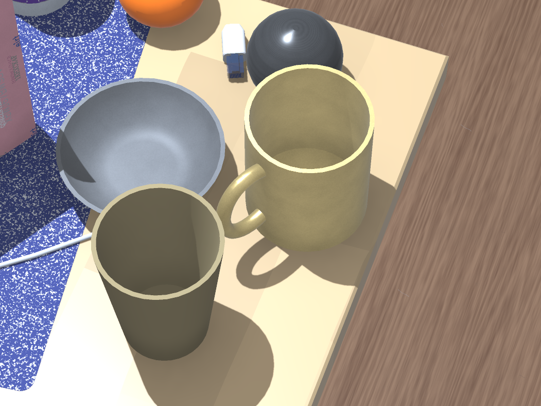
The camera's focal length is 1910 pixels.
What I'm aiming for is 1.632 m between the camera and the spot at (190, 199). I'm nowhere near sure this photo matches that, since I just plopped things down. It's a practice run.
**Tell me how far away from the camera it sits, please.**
1.17 m.

